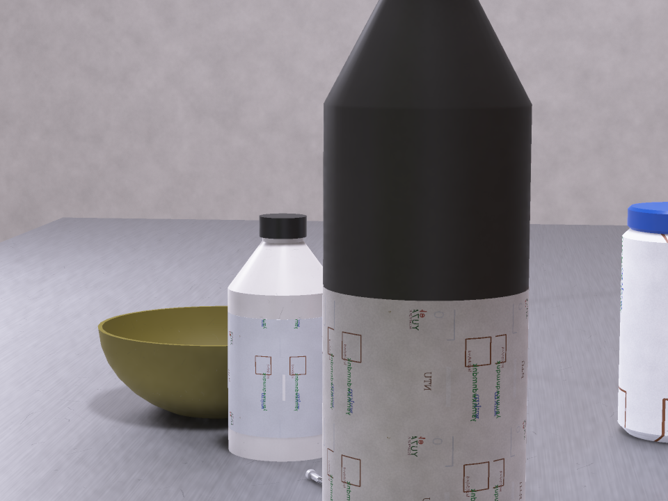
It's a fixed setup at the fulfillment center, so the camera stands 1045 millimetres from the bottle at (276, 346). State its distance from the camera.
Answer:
1045 millimetres
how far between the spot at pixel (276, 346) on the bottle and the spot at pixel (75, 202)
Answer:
2833 millimetres
